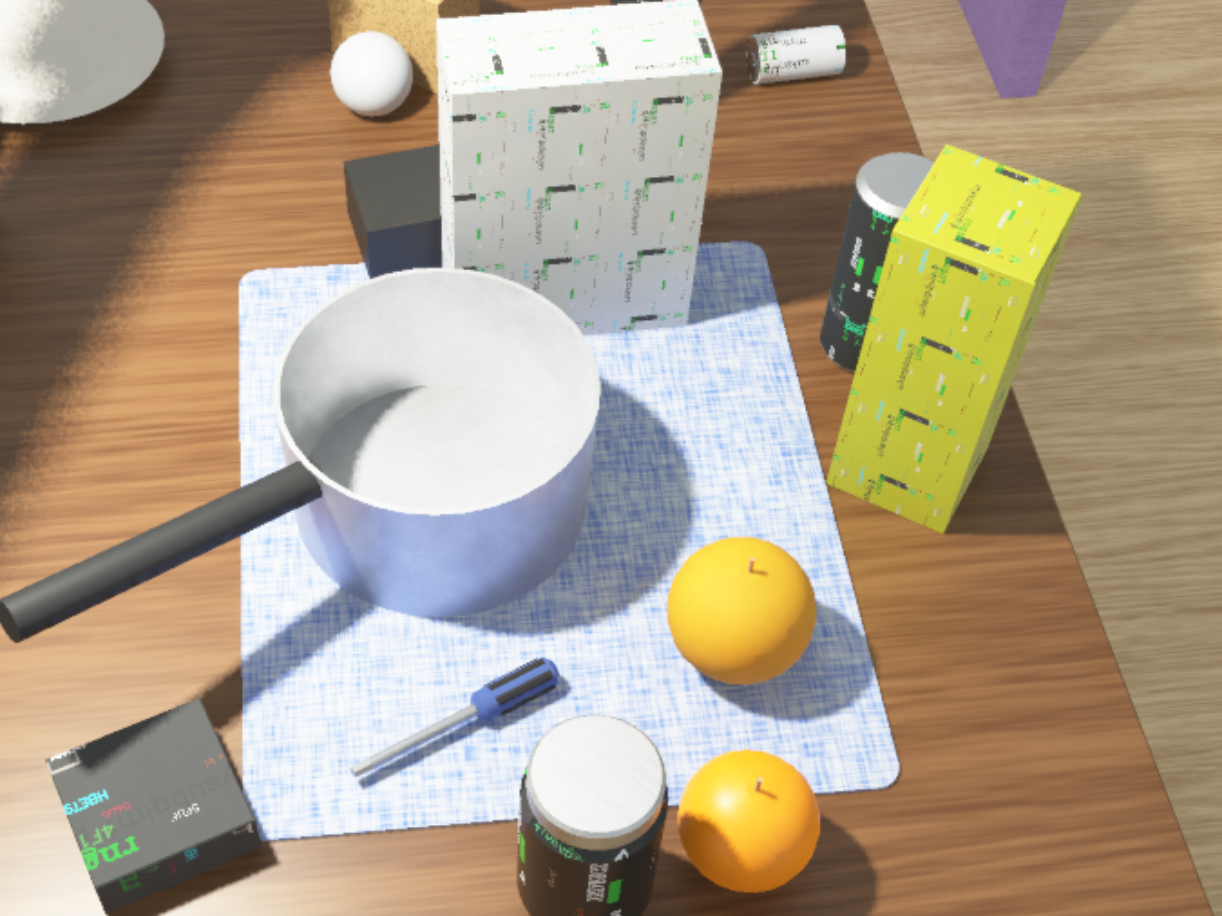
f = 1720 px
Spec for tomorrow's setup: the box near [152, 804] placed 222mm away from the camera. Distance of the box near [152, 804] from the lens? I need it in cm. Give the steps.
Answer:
Real size ≈ 7.8 cm
Endpoints: (75, 836), (232, 774)
Size in pixels = √((232 - 75)² + (836 - 774)²) = 169 px
Distance = focal length × real size / size in pixels = 1720 × 7.8 / 169 = 79.4 cm
